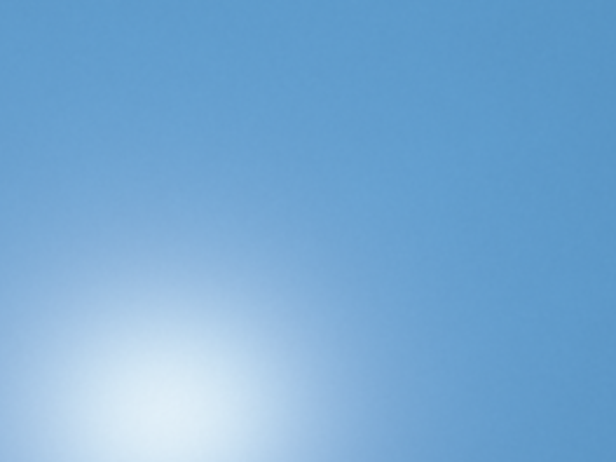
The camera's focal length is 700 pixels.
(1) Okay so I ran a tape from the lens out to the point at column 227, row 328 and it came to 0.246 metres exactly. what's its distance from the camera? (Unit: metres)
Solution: 0.246 metres
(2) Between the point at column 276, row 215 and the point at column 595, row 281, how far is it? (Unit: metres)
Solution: 0.113 metres
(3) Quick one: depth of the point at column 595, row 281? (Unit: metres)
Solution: 0.215 metres
